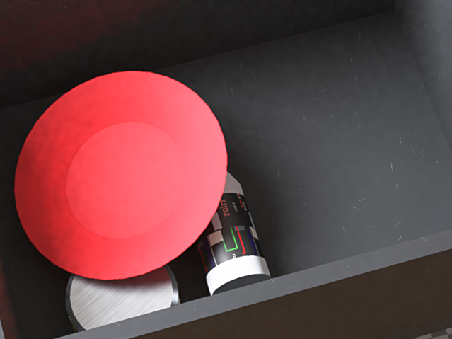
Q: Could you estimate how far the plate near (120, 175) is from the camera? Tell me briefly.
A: 108.4 cm.
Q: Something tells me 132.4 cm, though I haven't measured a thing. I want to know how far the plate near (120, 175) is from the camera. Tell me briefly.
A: Maybe 108.4 cm.
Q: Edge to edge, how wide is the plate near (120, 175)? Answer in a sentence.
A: My estimate is 16.9 cm.
